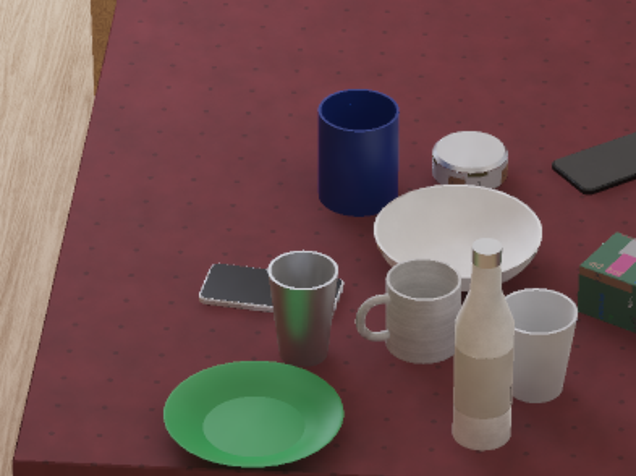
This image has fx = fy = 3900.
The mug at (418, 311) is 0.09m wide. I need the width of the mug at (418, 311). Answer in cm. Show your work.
Actual size ≈ 9.0 cm (from the question)
There's nothing to calculate: the width is 9.0 cm.
